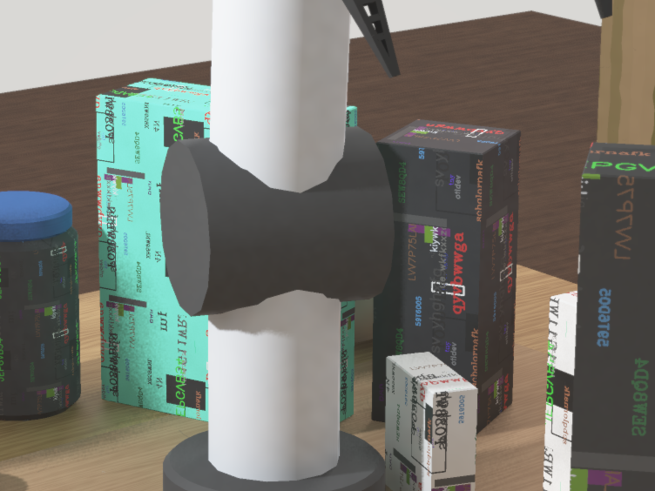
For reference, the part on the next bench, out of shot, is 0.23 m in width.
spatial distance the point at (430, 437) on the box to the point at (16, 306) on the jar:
0.31 m
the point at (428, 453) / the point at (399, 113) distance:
5.11 m
